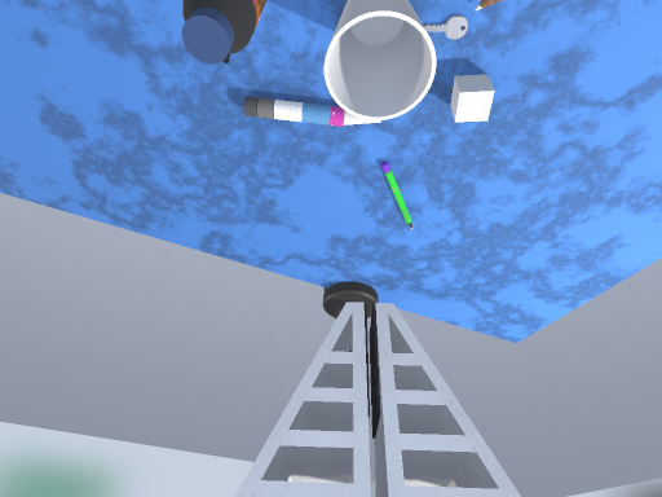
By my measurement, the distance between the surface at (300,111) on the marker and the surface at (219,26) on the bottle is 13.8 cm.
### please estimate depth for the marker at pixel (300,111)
The depth is 35.9 cm.

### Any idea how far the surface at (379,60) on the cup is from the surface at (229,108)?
Straight line: 14.5 cm.

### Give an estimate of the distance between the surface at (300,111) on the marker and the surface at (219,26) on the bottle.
It comes to 13.8 cm.

